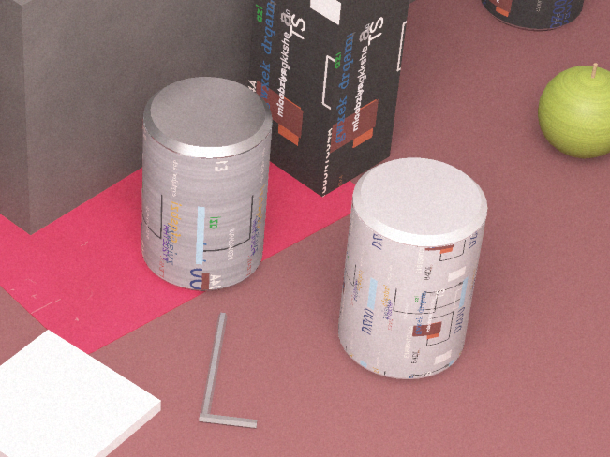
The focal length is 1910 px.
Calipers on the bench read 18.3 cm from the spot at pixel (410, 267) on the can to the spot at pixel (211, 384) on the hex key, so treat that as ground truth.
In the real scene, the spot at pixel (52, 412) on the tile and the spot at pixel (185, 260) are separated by 17.6 cm, point to point.
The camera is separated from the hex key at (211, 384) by 145.8 cm.
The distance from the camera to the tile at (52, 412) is 141.8 cm.
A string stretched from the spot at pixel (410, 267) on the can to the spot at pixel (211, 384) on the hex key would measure 18.3 cm.
